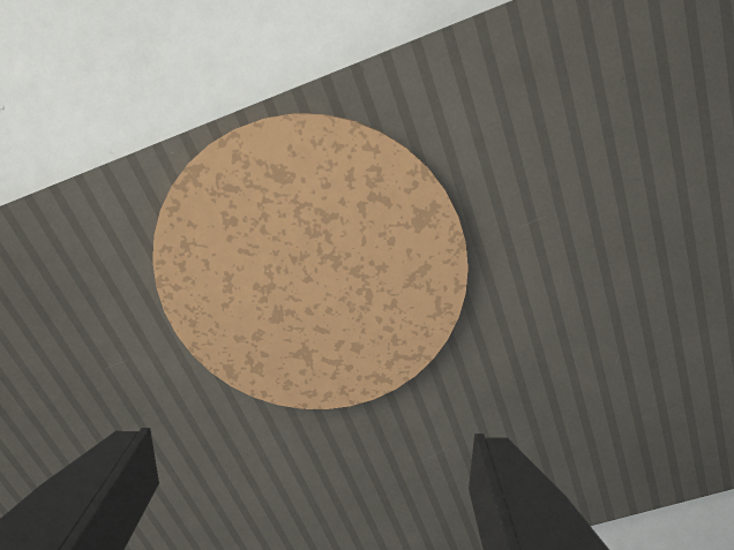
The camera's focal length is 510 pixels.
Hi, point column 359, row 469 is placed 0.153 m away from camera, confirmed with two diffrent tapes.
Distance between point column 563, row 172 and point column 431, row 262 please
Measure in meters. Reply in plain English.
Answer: Point column 563, row 172 and point column 431, row 262 are 0.038 m apart.
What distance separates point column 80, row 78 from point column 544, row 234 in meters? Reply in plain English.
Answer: Point column 80, row 78 and point column 544, row 234 are 0.115 m apart.
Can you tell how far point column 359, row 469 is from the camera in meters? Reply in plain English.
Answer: Point column 359, row 469 sits 0.153 m from the camera.
